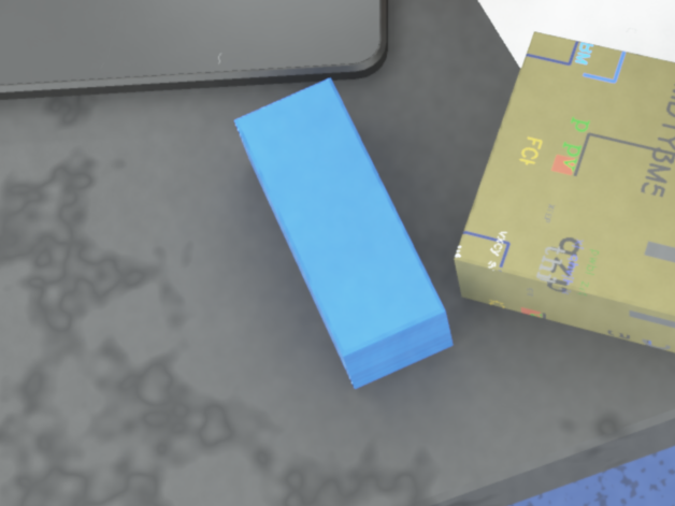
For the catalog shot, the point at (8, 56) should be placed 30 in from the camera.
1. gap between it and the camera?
Its depth is about 25.2 in.
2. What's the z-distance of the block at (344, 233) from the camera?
22.6 in from the camera.
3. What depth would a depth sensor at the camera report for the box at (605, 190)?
The camera is 22.3 in from the box at (605, 190).
